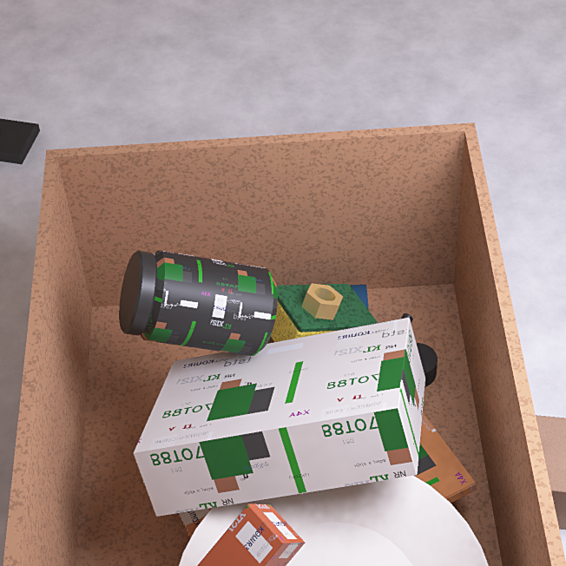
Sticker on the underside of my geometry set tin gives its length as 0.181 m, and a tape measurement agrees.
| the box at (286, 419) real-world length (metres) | 0.243 |
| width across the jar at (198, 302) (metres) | 0.077 |
